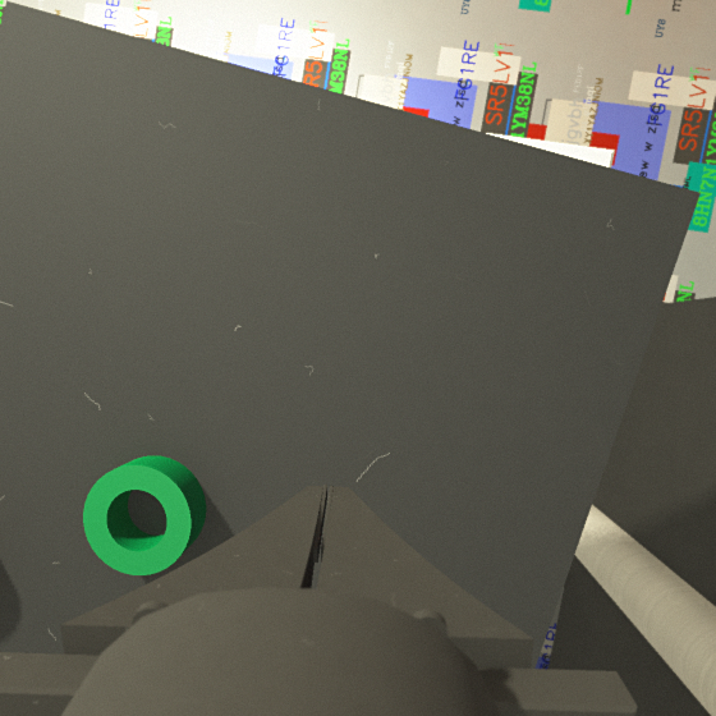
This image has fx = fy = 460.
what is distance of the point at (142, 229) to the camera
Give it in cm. 24.4
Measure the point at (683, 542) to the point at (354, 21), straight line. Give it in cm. 98.4
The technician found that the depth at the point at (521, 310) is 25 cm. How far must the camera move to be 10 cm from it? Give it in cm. 15
